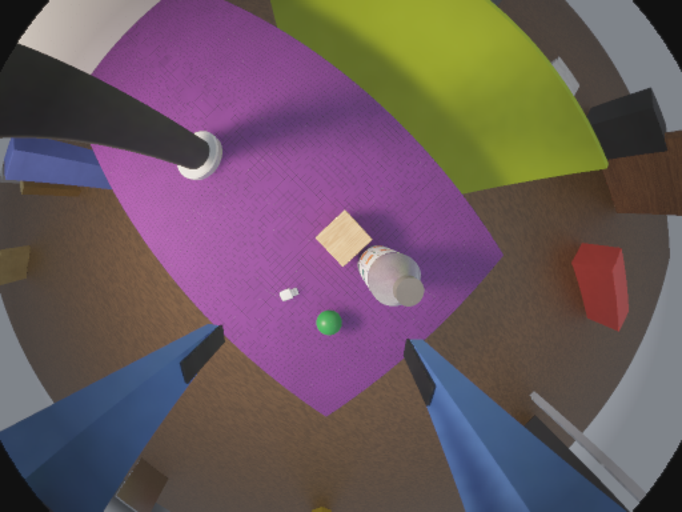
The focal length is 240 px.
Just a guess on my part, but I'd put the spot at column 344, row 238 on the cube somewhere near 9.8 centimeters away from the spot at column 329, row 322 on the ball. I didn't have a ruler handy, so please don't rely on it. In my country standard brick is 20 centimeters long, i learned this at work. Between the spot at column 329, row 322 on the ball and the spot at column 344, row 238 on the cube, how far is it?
Approx. 13.6 centimeters.

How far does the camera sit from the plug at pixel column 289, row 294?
Approx. 39.5 centimeters.

